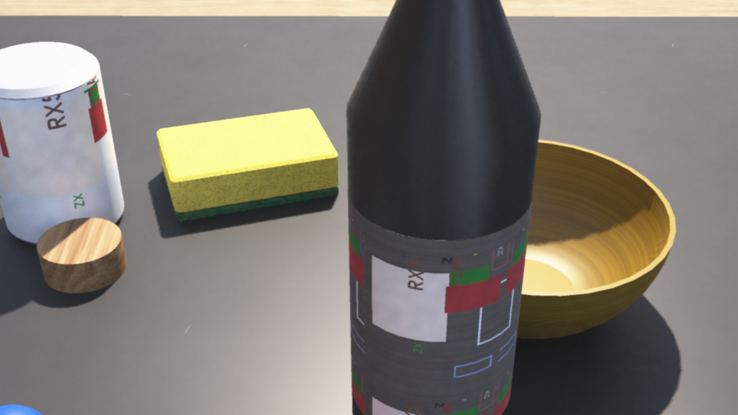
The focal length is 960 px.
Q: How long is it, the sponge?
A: It comes to about 11.4 centimetres.
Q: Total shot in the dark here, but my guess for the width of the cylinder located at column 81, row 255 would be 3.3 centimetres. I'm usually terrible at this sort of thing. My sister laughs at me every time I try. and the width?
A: roughly 4.8 centimetres
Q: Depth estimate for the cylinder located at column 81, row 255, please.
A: Estimated at 56.5 centimetres.
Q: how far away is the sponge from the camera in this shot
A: 63.3 centimetres, roughly.
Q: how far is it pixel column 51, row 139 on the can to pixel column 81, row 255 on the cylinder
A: It comes to 7 centimetres.
